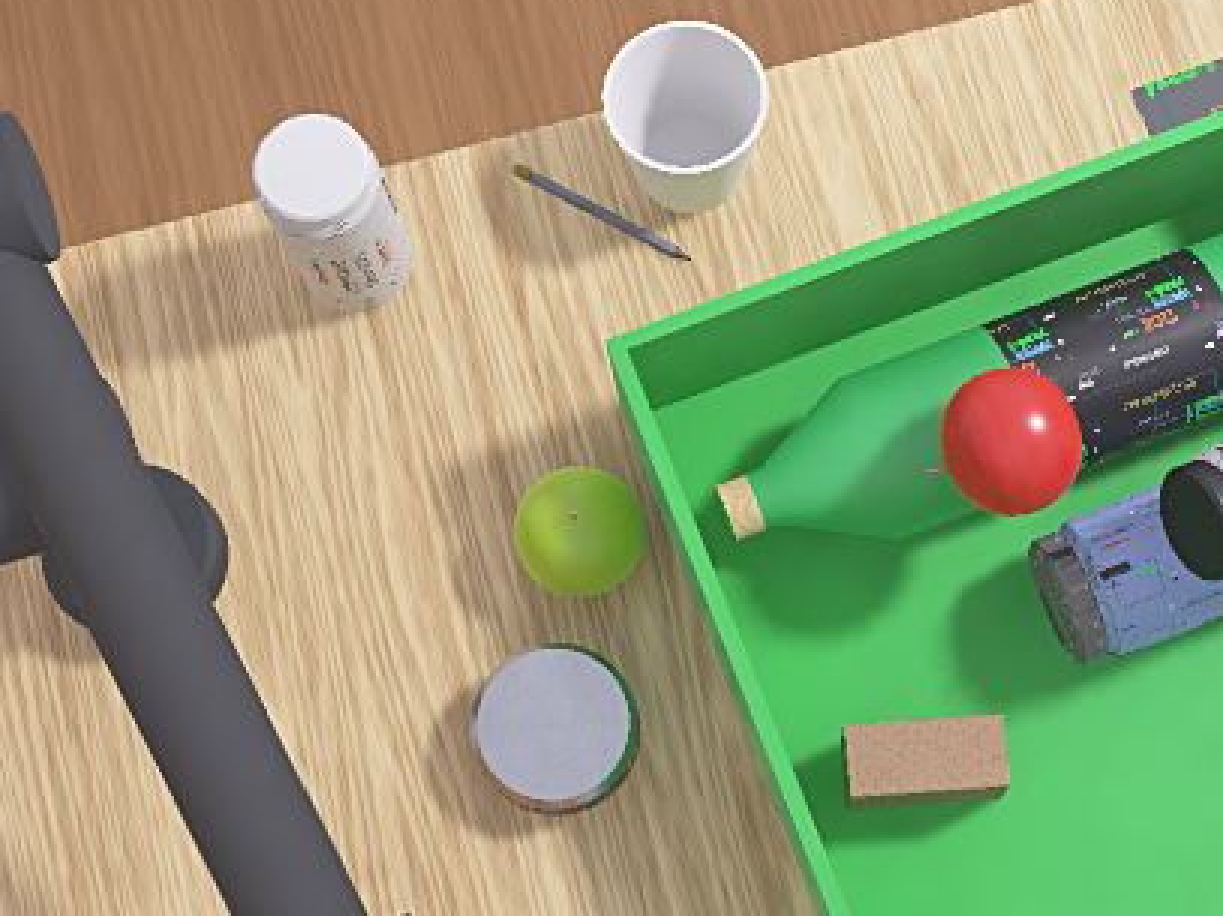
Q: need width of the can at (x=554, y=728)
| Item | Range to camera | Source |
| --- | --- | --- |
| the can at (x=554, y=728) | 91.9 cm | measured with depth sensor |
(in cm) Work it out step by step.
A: Depth = 91.9 cm (your figure)
Opposite edges: (470, 729), (638, 729)
Apparent size = 638 - 470 = 168 px
Focal length ≈ 2370 px
Physical size = depth × apparent size / focal length = 91.9 × 168 / 2370 = 6.5 cm
